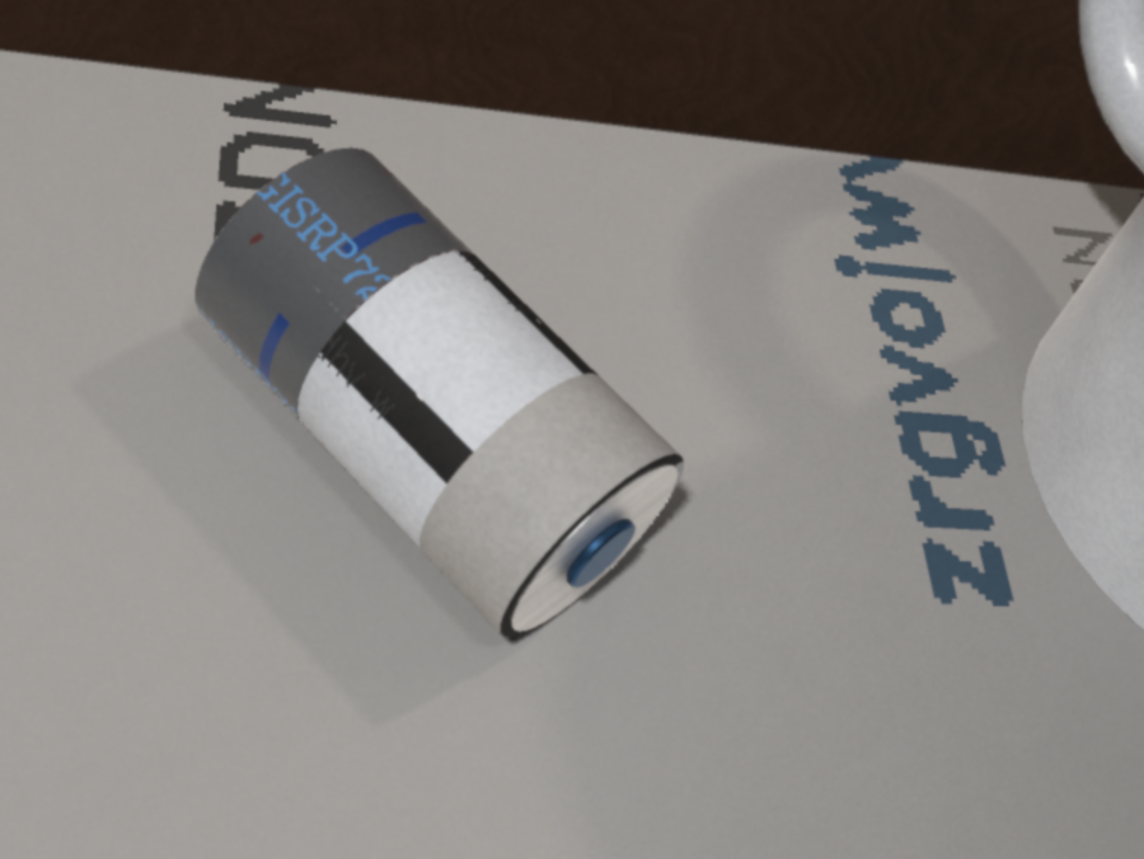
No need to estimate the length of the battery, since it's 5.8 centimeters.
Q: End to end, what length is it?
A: 5.8 centimeters
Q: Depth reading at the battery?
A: About 18.5 centimeters
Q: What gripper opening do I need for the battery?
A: About 2.7 centimeters
